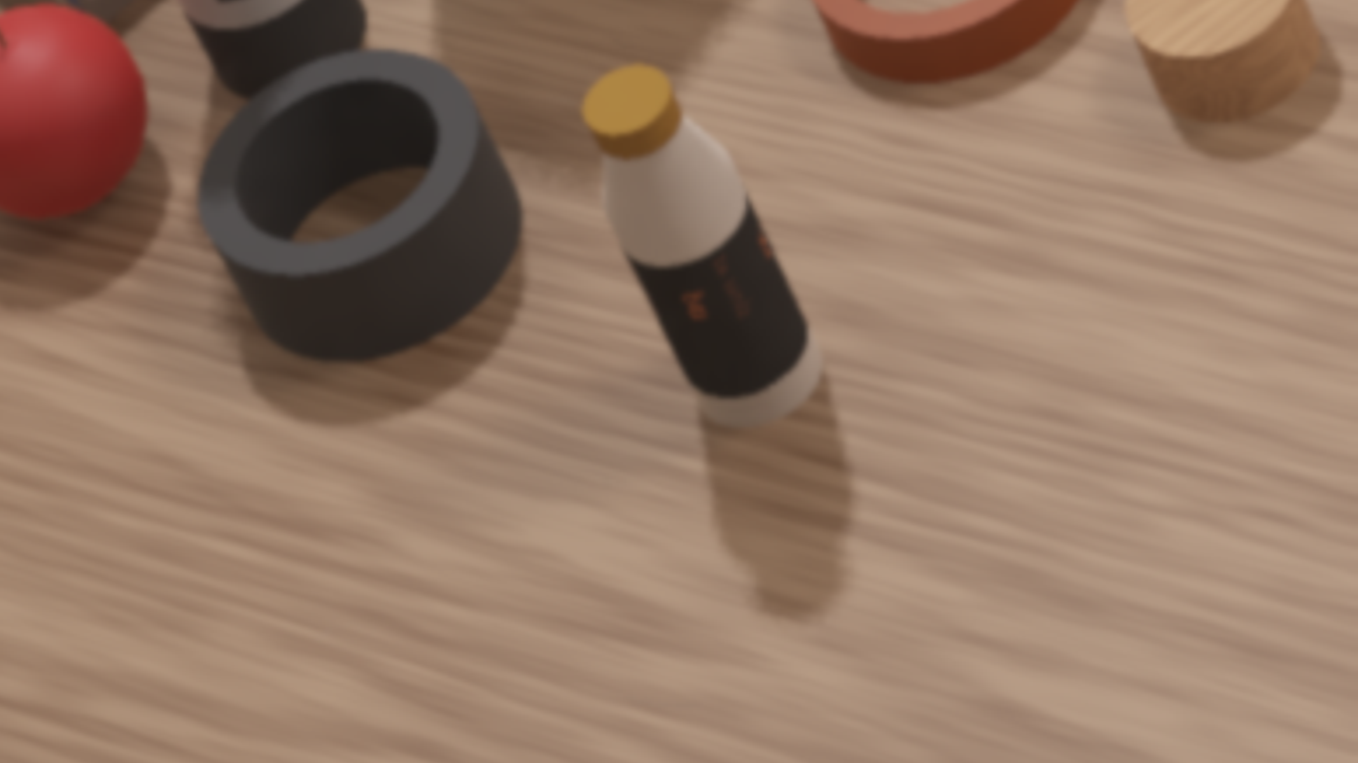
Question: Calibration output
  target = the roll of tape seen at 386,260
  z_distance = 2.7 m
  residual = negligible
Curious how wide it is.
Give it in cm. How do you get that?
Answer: Depth = 270.0 cm (given)
Edge pixels: (228, 272), (491, 141)
Size in pixels = sqrt((491 - 228)**2 + (272 - 141)**2) = 294 px
Focal length ~ 7680 px
True size = depth * size in pixels / focal length = 270.0 * 294 / 7680 = 10.3 cm
